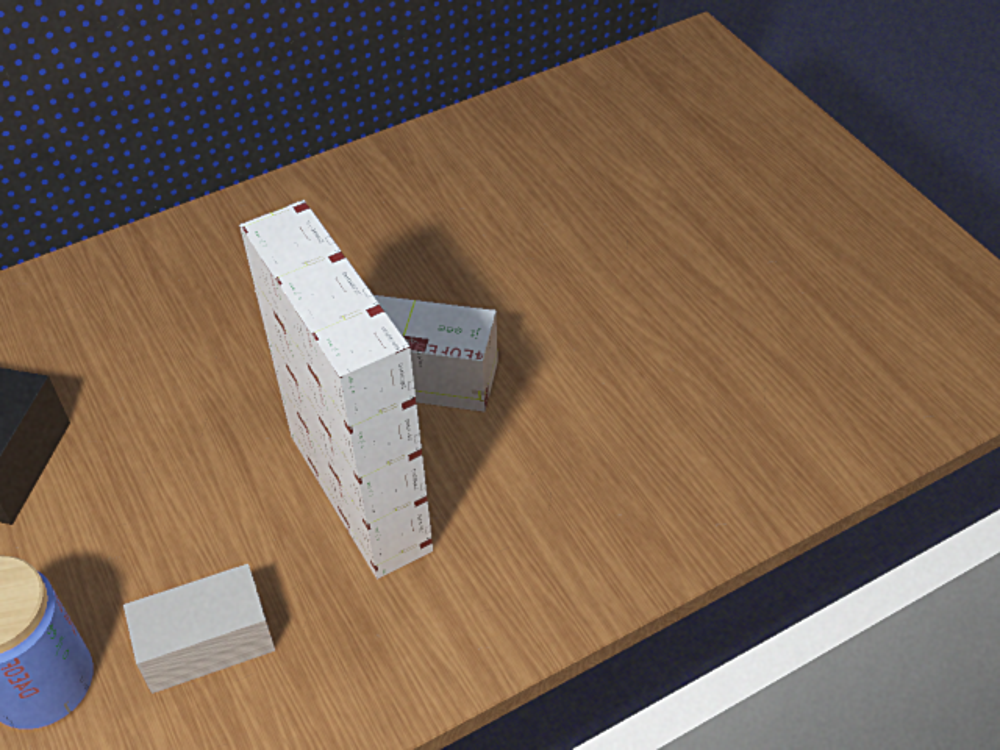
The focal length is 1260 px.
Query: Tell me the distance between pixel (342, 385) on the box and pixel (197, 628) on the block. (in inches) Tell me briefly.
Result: I get 10.4 in.
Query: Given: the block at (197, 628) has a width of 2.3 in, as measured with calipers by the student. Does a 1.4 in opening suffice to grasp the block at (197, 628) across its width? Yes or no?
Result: no
